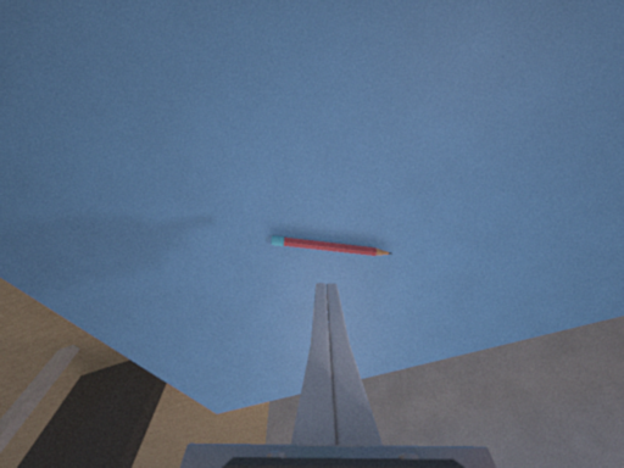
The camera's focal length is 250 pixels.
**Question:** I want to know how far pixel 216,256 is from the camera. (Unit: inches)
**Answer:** 11 inches

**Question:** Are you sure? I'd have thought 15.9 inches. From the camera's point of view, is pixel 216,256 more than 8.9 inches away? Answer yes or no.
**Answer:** yes

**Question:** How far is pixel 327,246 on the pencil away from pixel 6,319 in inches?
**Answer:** 77.5 inches

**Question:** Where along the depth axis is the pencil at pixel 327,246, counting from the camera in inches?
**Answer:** 10.5 inches

